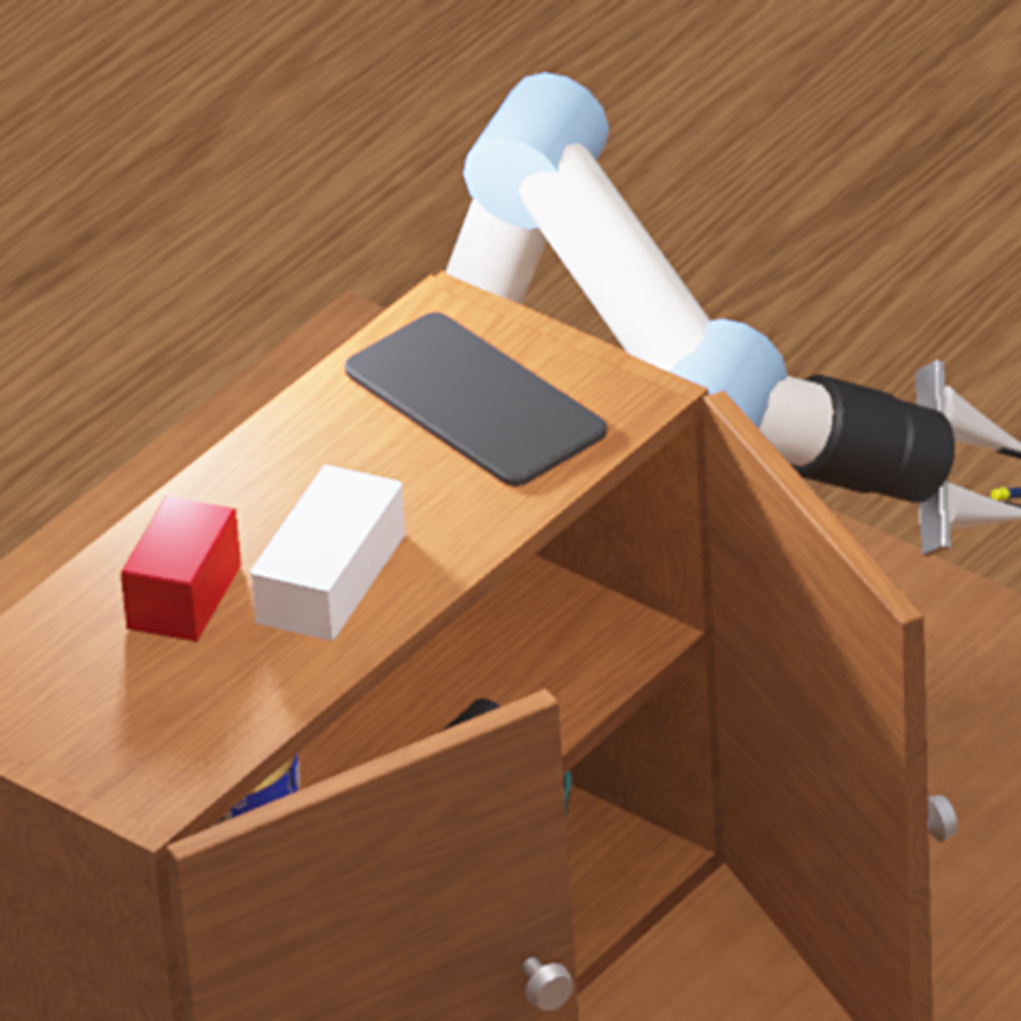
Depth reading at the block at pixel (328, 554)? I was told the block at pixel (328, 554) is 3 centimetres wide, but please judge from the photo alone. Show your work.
True size ≈ 5.7 cm
Edges: (286, 524), (370, 581)
Apparent size = sqrt((370 - 286)^2 + (581 - 524)^2) = 102 px
Focal length ≈ 7230 px
Distance from the camera = focal length * true size / apparent size = 7230 * 5.7 / 102 = 404.0 cm
